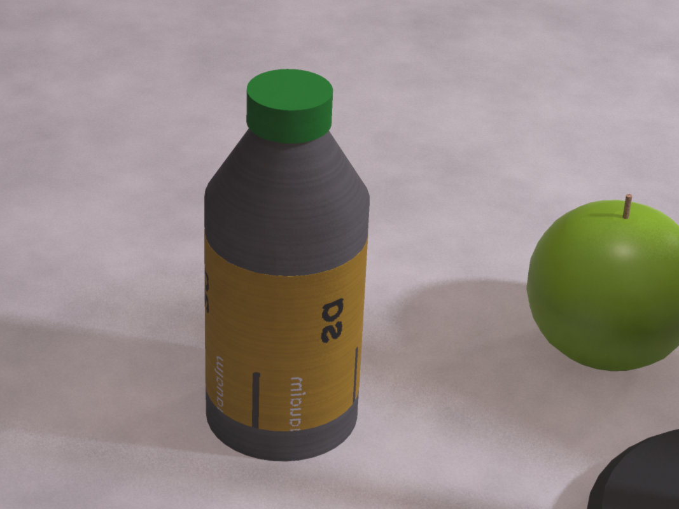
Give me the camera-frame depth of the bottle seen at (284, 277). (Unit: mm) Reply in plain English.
That's 592 mm.
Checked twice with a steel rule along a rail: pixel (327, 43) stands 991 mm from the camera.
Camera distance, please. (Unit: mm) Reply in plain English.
The camera is 991 mm from pixel (327, 43).
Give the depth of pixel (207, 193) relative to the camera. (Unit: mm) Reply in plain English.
The depth is 645 mm.
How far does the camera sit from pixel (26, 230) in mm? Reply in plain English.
That's 815 mm.
